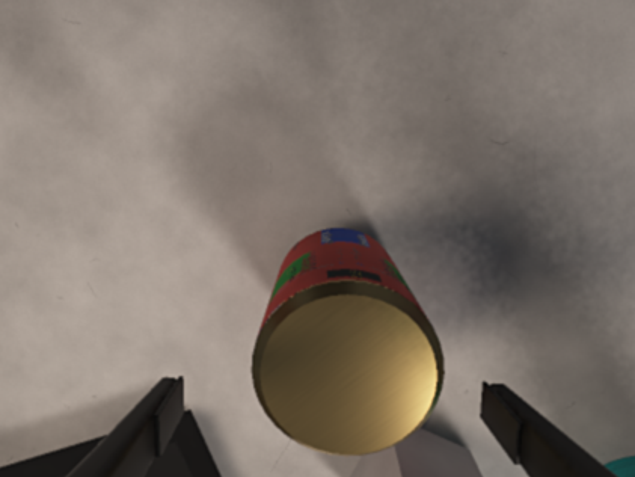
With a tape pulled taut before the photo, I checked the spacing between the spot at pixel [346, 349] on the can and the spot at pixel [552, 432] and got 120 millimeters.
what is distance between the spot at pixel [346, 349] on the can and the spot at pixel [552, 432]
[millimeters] 120 millimeters
